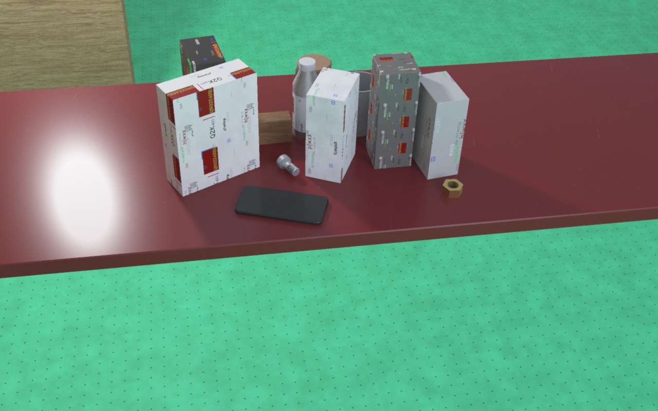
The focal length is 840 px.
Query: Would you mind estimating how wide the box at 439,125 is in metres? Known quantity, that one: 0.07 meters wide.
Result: 0.07 meters
